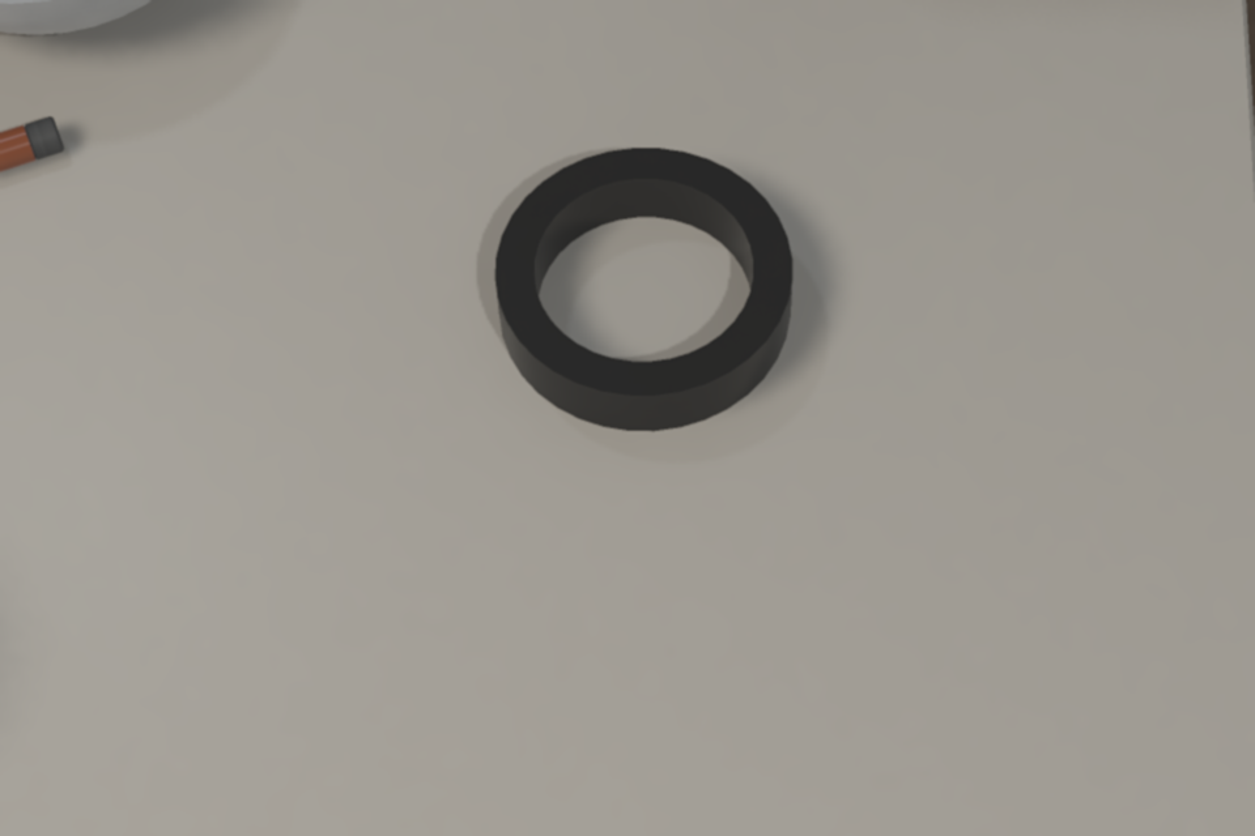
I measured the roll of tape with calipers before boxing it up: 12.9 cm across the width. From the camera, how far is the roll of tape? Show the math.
Actual span = 12.9 cm (given)
Edges: (496, 289), (791, 289)
Apparent span = 791 - 496 = 295 px
Focal length: about 2560 px
Depth = focal length * actual span / apparent span = 2560 * 12.9 / 295 = 111.9 cm
